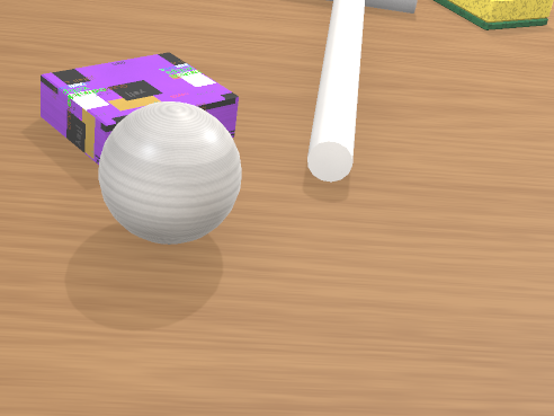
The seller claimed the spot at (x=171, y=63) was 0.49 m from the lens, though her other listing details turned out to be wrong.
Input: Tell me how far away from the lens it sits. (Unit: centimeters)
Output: 58.5 centimetres
